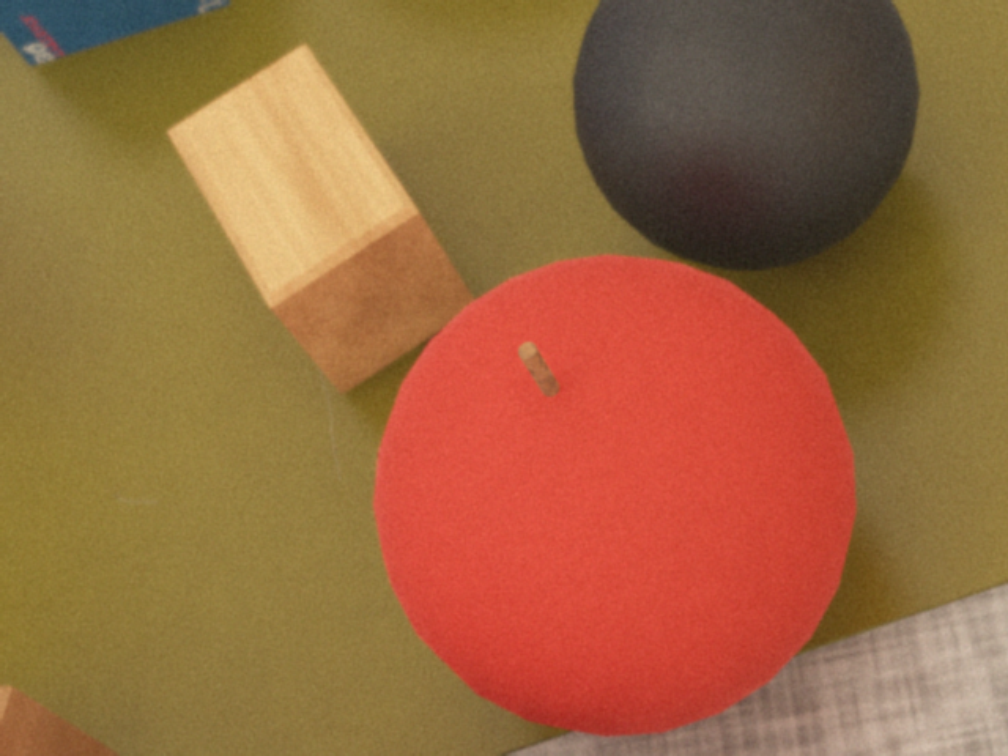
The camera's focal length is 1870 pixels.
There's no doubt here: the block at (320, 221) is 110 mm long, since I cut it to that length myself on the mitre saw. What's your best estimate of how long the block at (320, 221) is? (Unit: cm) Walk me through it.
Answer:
Actual size: about 11.0 cm (given)
Answer: 11.0 cm
